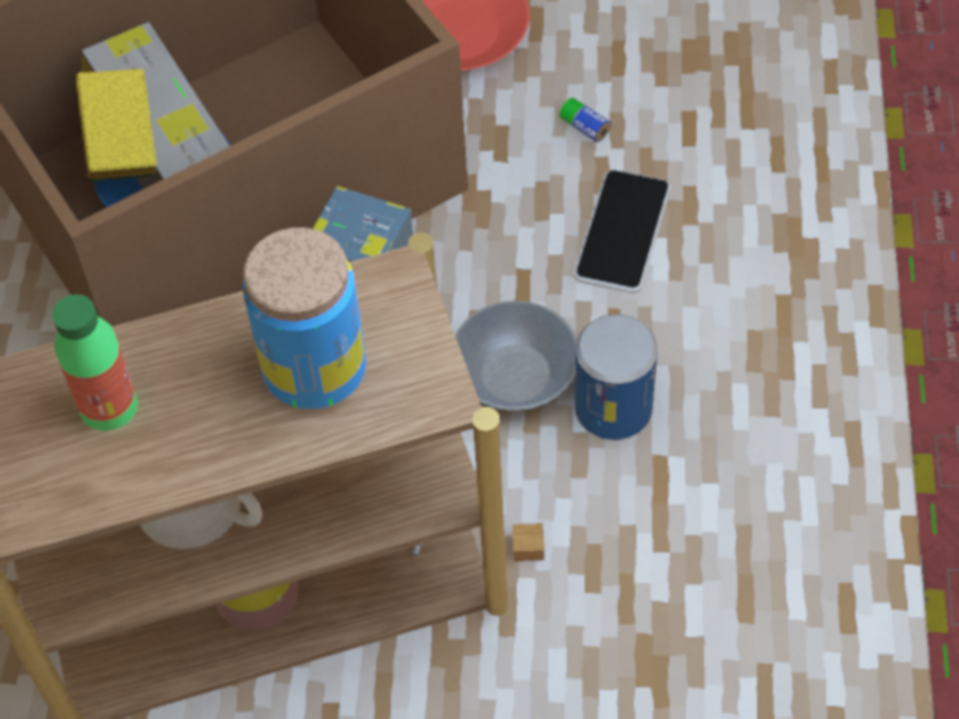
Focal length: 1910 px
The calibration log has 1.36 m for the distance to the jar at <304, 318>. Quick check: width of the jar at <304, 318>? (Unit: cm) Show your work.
Distance from the camera = 136.0 cm, as given
Endpoints: (253, 328), (357, 307)
Size in pixels = sqrt((357 - 253)^2 + (328 - 307)^2) = 106 px
True size = distance from the camera * size in pixels / focal length = 136.0 * 106 / 1910 = 7.5 cm
